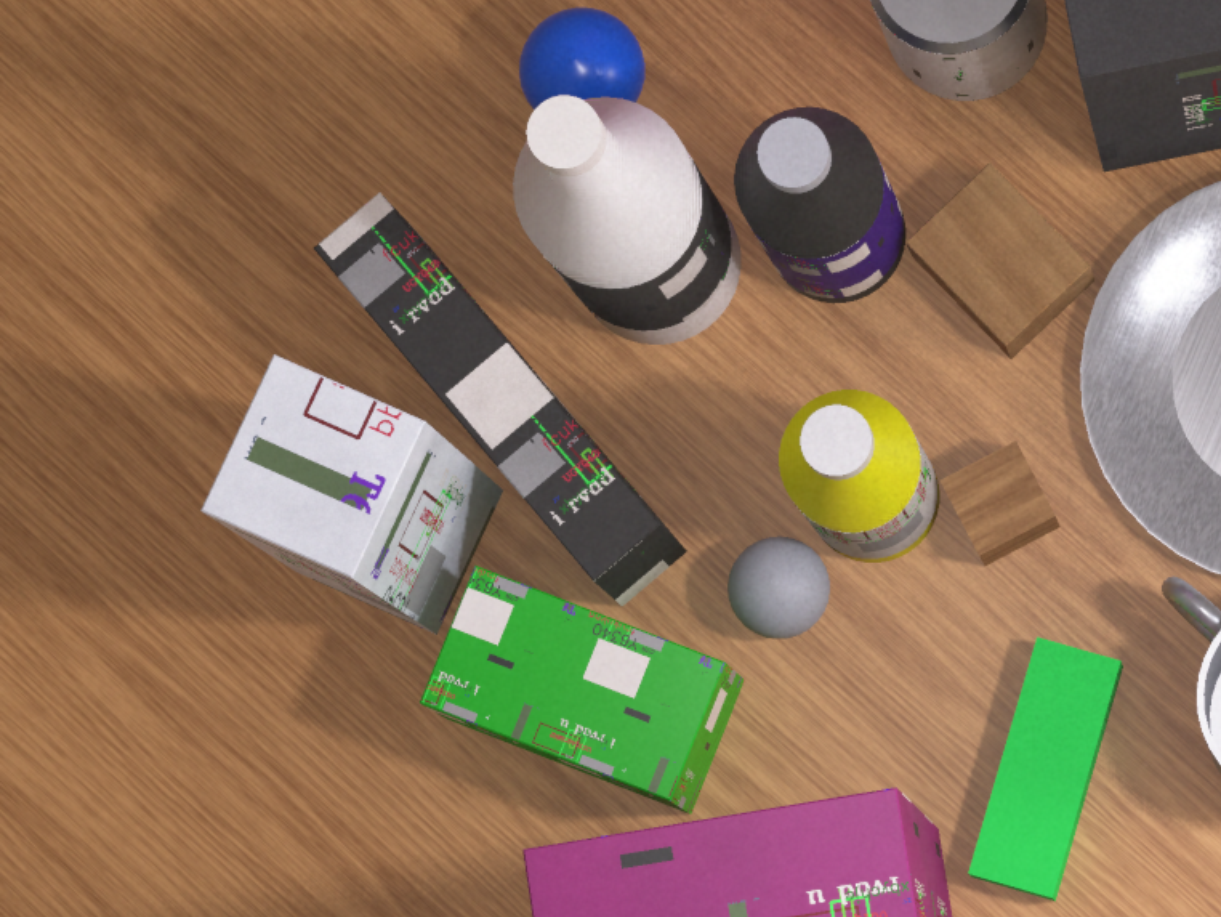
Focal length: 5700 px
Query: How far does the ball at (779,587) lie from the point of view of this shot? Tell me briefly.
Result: About 2.51 m.
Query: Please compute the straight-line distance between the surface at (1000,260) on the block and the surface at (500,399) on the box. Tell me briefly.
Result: roughly 0.23 m
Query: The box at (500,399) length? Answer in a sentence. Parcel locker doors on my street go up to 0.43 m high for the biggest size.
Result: My estimate is 0.21 m.
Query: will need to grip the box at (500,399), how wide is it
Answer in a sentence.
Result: It's about 0.04 m across.
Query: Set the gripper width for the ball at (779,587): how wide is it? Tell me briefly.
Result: Something like 0.04 m.
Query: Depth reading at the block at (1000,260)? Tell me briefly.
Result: Somewhere near 2.53 m.
